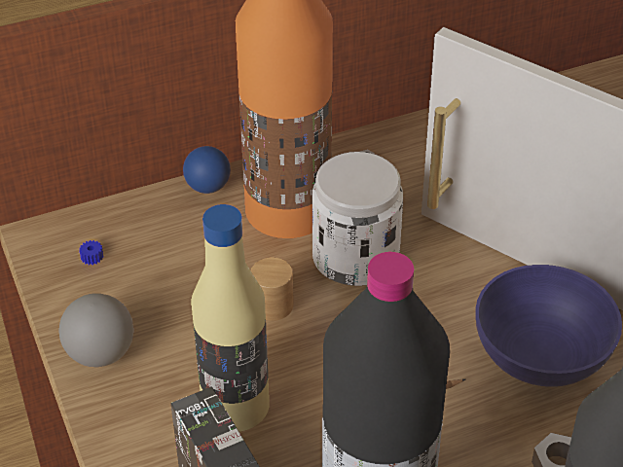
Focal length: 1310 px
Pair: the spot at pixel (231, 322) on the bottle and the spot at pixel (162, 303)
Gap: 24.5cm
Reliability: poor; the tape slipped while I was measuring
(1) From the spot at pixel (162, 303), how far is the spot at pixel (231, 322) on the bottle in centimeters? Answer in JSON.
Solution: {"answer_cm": 22.2}
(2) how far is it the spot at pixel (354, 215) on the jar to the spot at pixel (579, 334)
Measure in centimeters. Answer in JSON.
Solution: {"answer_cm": 23.5}
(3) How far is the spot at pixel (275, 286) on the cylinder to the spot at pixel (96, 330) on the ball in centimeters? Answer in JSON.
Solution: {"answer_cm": 16.9}
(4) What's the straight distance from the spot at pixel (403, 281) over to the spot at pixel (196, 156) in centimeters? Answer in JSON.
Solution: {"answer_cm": 53}
